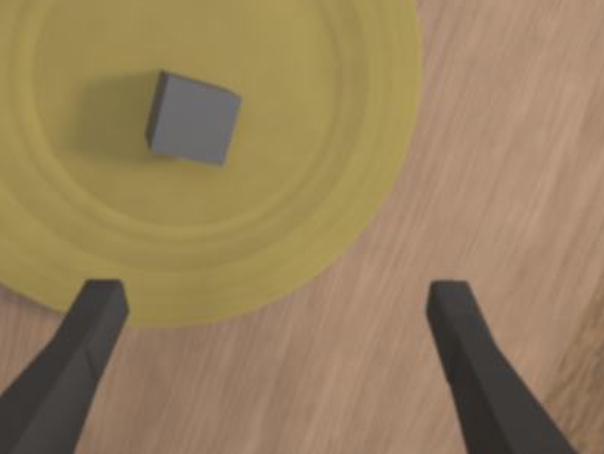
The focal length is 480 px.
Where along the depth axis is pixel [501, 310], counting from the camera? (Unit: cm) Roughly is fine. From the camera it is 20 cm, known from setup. That's given as 20 cm.
